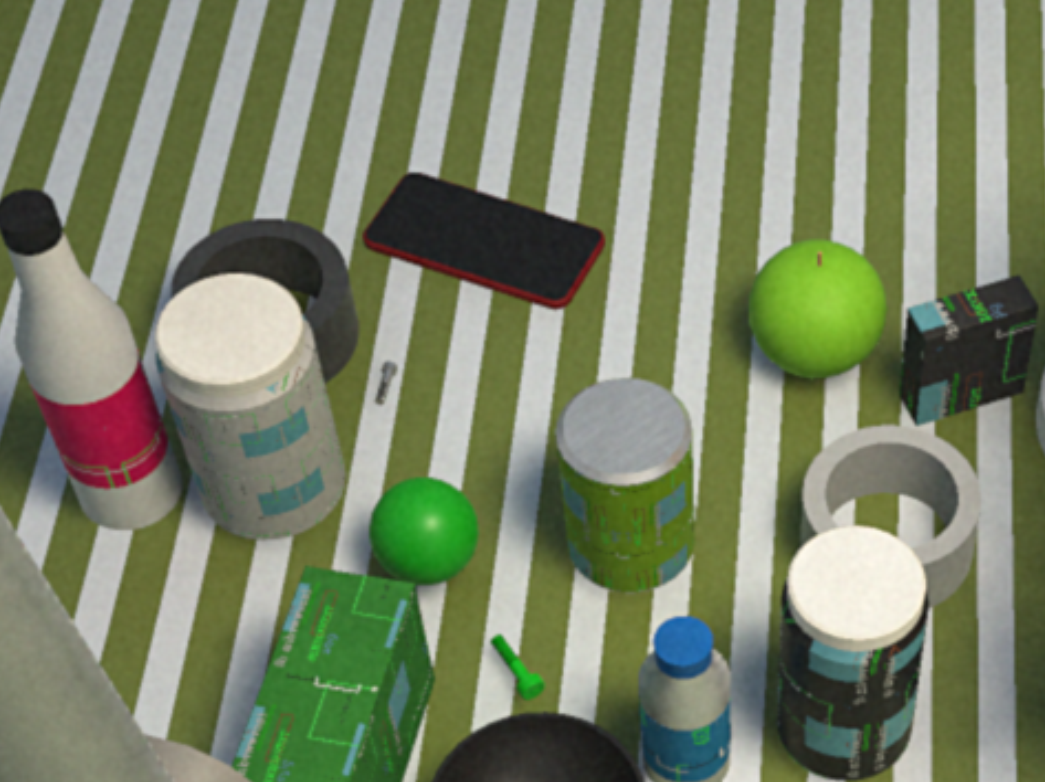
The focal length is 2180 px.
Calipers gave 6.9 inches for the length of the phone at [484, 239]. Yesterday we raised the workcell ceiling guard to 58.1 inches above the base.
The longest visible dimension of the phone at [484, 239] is 6.9 inches.
